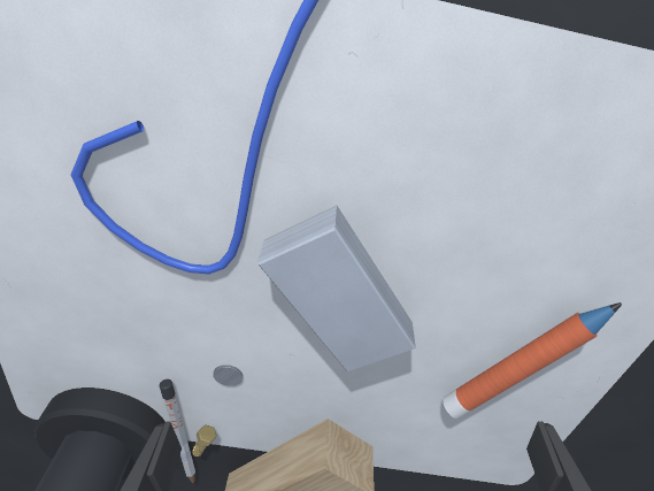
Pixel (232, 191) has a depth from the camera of 222 mm.
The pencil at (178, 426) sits 327 mm from the camera.
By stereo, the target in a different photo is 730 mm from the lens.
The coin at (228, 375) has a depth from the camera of 300 mm.
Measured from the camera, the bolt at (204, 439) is 328 mm away.
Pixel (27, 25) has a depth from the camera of 184 mm.
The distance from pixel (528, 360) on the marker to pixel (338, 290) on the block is 126 mm.
